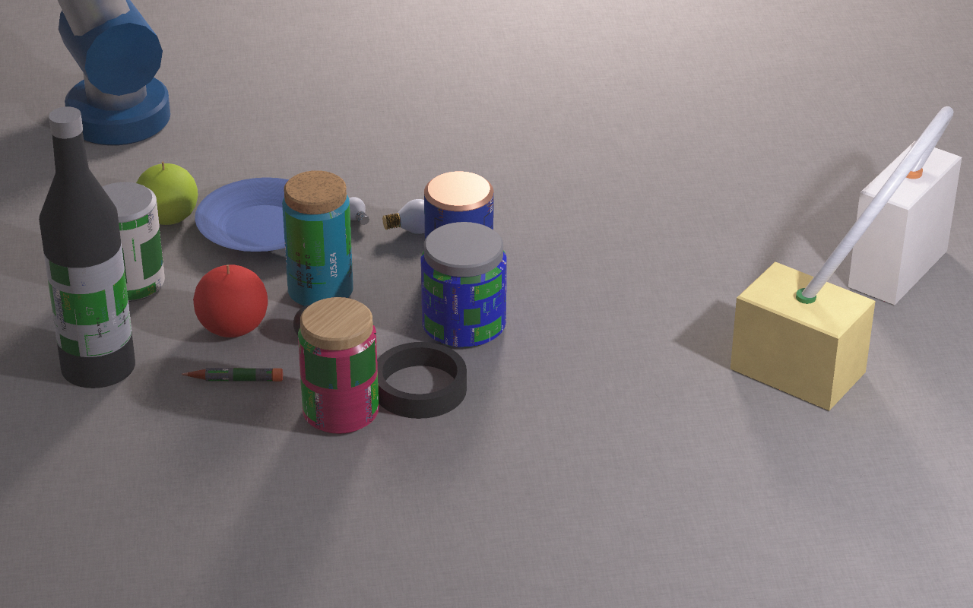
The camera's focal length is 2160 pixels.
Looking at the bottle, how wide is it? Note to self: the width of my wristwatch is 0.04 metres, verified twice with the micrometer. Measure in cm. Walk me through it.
Distance ≈ 211.2 cm
Endpoints: (43, 252), (120, 241)
Apparent size = √((120 − 43)² + (252 − 241)²) = 78 px
Physical size = distance × apparent size / focal length = 211.2 × 78 / 2160 = 7.6 cm
